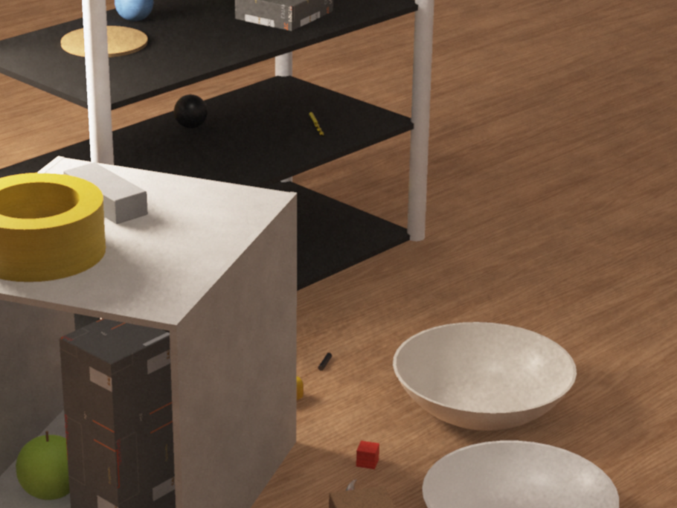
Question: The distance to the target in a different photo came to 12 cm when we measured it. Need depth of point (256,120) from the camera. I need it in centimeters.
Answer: Approximately 203 cm.

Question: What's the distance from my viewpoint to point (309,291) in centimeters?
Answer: Approximately 197 cm.

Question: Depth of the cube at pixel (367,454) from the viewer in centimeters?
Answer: Approximately 163 cm.

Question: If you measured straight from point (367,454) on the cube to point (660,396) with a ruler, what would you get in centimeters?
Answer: Approximately 34 cm.

